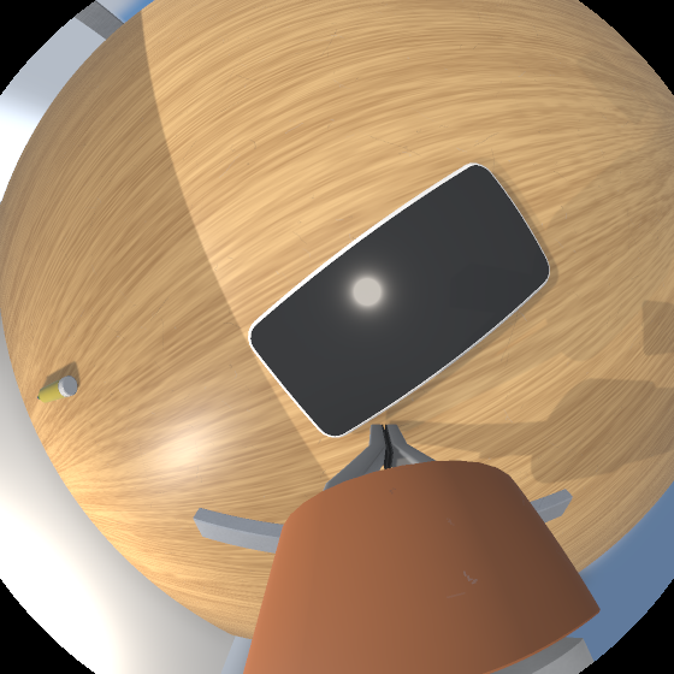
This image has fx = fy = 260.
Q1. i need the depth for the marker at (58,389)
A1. ~13 cm

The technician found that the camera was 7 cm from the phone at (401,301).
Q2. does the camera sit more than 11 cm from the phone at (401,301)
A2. nope

